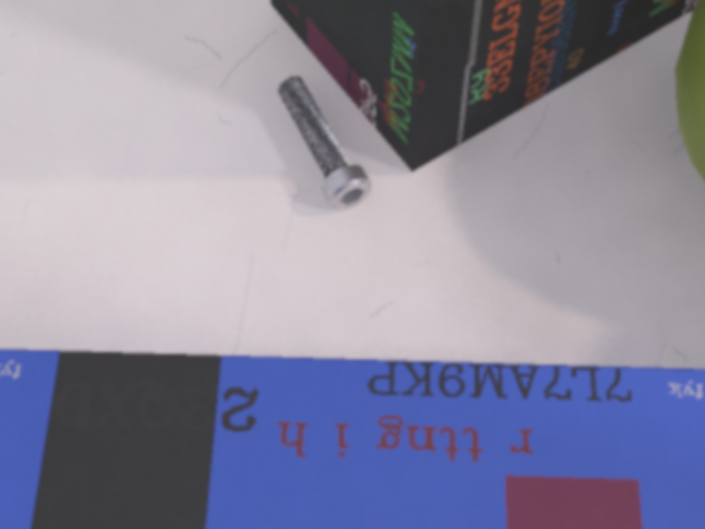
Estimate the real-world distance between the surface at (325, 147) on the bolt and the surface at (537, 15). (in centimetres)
4.9 centimetres.
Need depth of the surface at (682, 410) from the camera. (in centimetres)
21 centimetres.
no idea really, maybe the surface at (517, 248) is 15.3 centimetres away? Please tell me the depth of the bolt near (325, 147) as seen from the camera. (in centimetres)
27.2 centimetres.
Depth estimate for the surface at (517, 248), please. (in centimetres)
26.9 centimetres.
